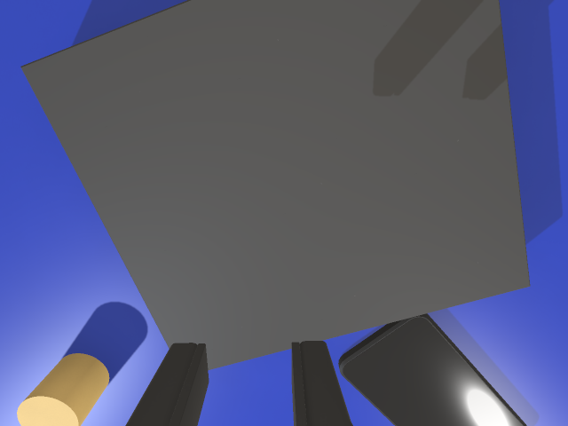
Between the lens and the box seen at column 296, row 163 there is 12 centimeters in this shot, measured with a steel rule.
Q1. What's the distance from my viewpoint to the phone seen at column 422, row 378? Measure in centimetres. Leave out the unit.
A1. 16.8

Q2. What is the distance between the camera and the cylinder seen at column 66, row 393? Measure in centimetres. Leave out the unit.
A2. 15.2

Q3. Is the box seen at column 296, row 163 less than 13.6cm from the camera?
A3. yes

